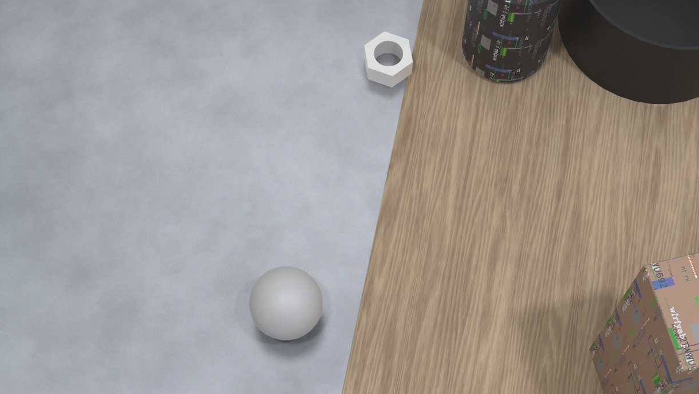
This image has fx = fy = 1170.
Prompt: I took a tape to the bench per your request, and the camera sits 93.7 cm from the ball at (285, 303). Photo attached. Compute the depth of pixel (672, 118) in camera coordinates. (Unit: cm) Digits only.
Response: 106.7

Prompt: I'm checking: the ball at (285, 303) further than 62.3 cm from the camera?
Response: Yes

